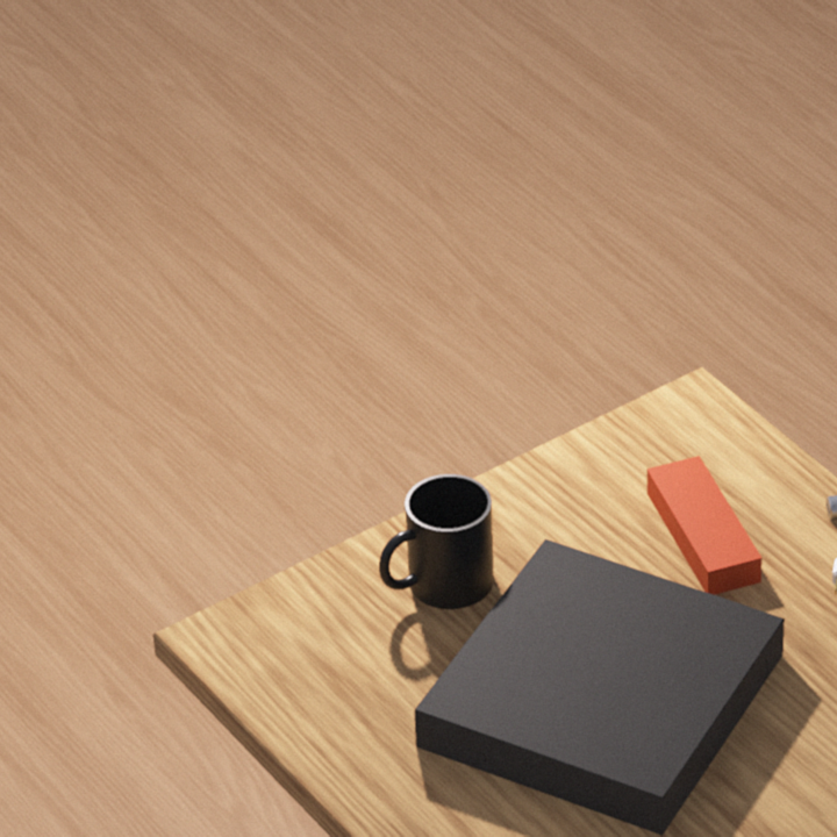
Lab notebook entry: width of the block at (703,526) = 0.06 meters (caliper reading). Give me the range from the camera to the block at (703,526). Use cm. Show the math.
Real size = 6.0 cm (as stated)
Edges: (676, 542), (731, 509)
Size in pixels = √((731 − 676)² + (542 − 509)²) = 64 px
Focal length ≈ 3740 px
Depth = focal length × real size ÷ size in pixels = 3740 × 6.0 ÷ 64 = 350.6 cm
